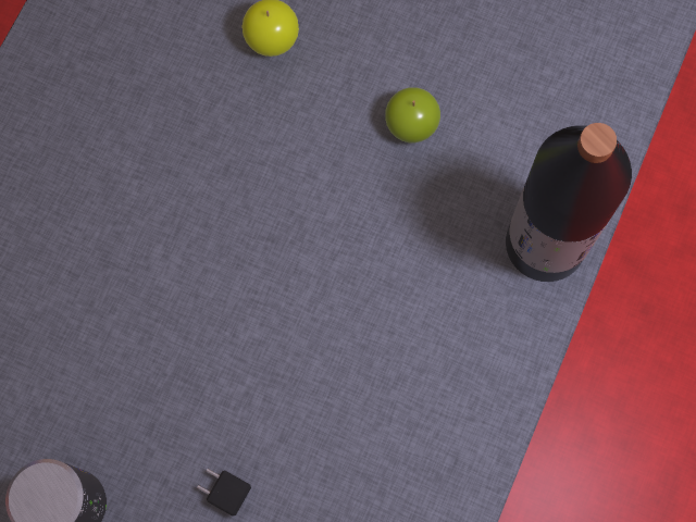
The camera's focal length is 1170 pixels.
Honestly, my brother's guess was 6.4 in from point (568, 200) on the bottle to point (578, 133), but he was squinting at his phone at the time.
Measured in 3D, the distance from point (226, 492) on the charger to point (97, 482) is 5.2 in.
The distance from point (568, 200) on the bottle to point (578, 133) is 2.3 in.
